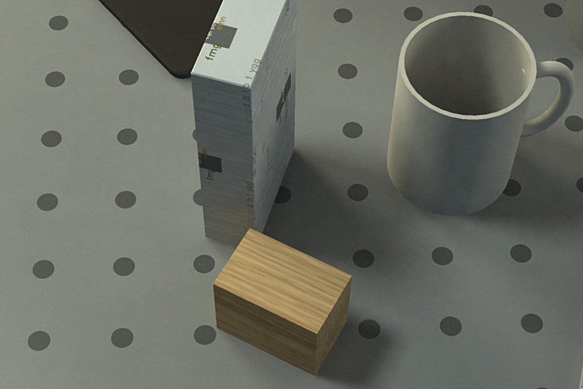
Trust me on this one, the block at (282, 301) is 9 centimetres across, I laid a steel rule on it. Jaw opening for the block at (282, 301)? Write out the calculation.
Real span ≈ 9.0 cm (from the question)
No estimate is needed, so the answer is 9.0 cm.
